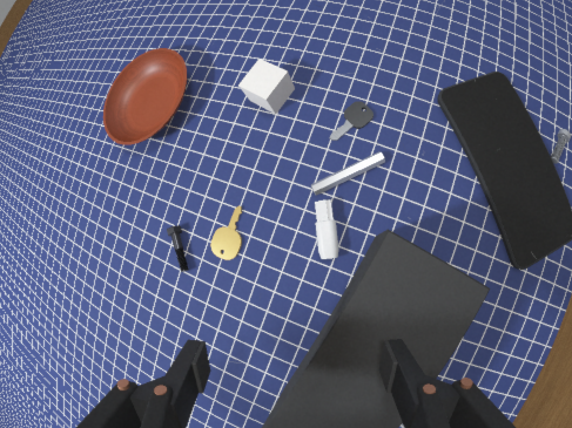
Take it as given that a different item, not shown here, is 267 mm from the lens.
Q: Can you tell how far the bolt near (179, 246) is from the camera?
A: 246 mm
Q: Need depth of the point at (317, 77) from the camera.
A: 243 mm
